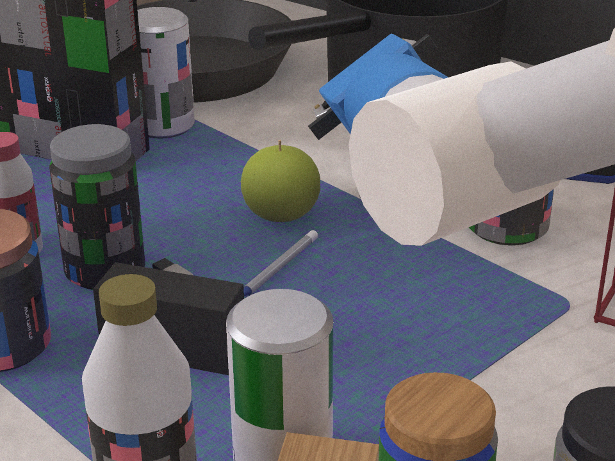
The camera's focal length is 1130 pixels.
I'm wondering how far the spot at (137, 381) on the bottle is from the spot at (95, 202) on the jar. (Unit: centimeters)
Around 30.7 centimetres.

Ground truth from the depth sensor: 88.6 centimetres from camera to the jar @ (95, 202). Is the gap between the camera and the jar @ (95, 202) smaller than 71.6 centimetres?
No.

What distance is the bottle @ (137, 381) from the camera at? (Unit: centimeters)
60.6 centimetres.

